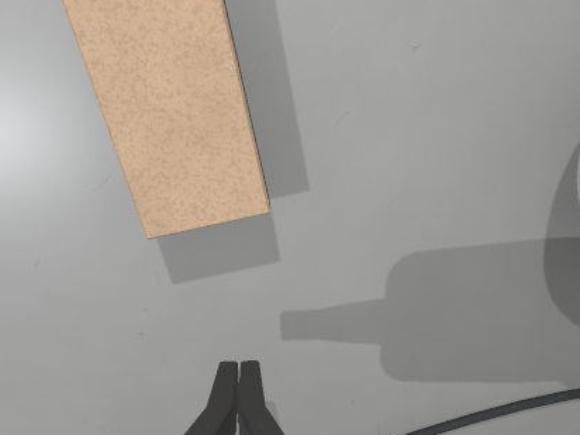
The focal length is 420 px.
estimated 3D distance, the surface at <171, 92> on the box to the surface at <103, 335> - 10cm.
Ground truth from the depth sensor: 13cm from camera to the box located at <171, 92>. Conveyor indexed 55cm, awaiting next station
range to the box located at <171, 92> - 13cm.
